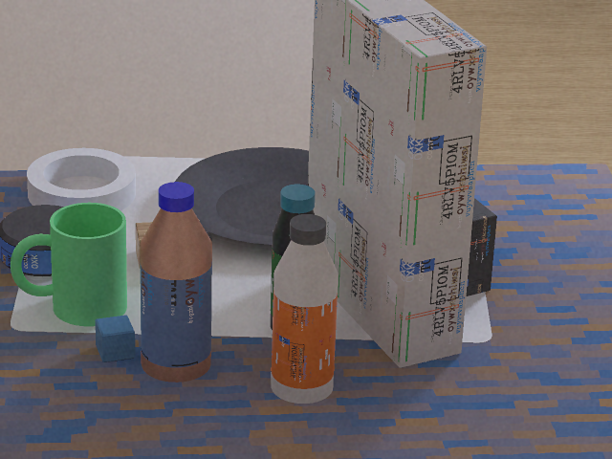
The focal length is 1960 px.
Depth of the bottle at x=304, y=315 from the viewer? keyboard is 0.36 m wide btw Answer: Approx. 1.62 m.
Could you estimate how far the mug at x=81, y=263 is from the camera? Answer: Approx. 1.73 m.
